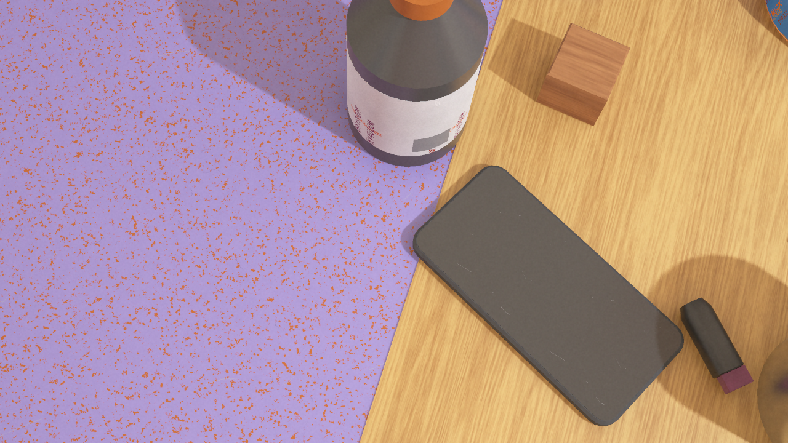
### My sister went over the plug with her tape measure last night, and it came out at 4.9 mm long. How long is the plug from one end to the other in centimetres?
About 4.9 cm, going by the photo. Is 4.9 mm a typo?

